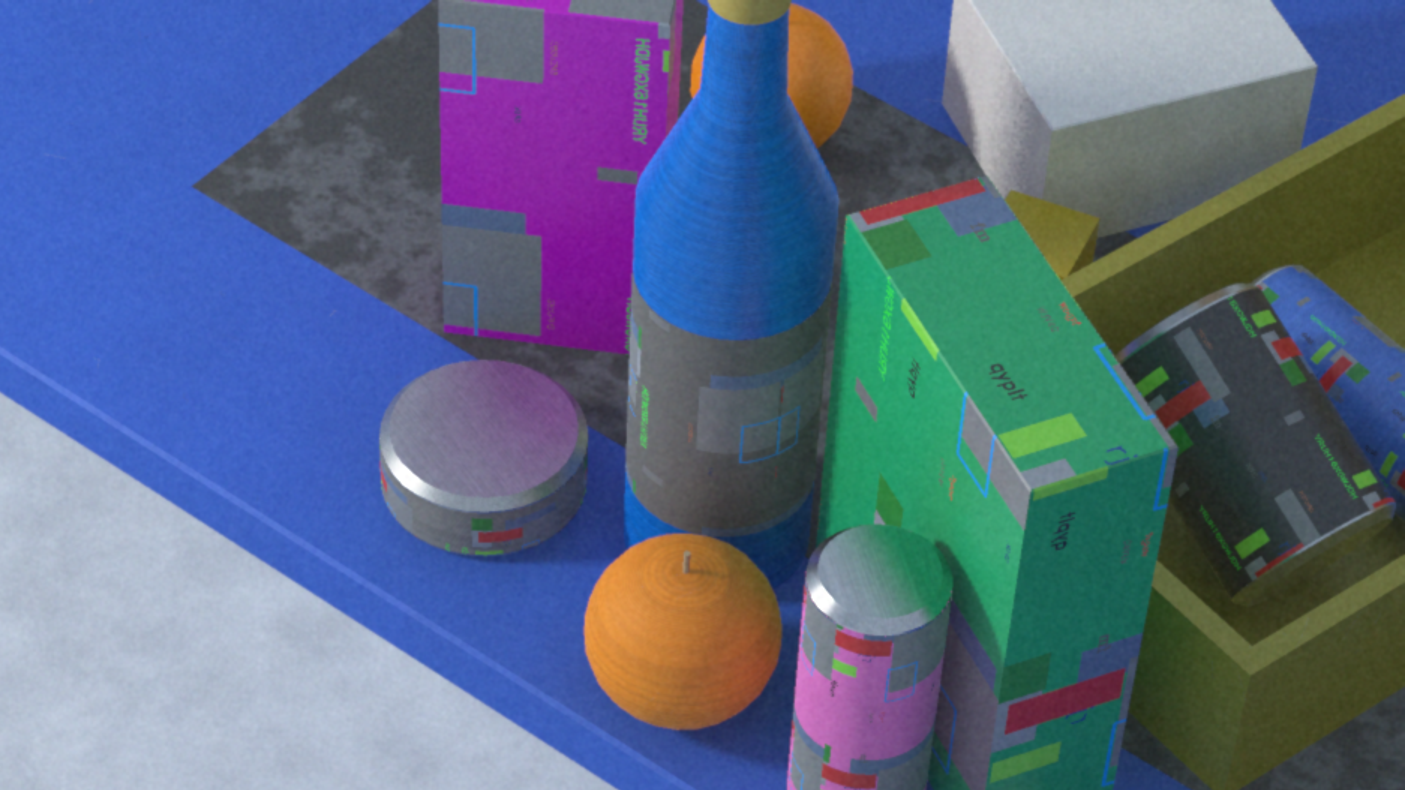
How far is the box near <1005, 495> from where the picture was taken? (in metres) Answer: Approximately 1.38 metres.
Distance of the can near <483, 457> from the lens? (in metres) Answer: Approximately 1.6 metres.
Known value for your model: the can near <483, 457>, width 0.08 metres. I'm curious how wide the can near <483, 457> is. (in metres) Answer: 0.08 metres.
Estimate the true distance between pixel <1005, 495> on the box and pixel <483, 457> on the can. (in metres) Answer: Approximately 0.28 metres.
